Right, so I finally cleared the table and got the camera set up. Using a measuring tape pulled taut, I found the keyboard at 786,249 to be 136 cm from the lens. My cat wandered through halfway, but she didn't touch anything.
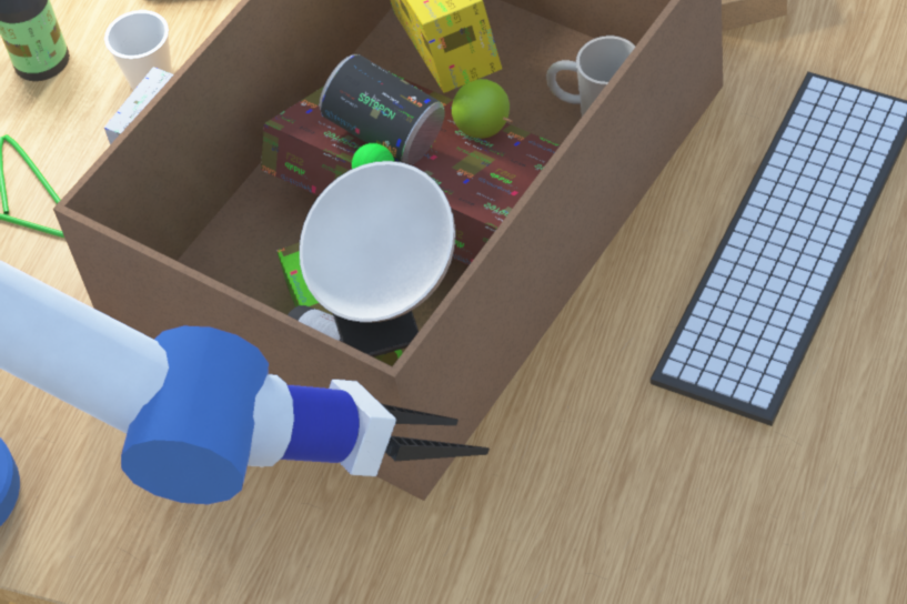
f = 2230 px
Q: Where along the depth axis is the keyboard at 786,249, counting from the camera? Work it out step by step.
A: Depth: about 136.0 cm, as given
Answer: 136.0 cm
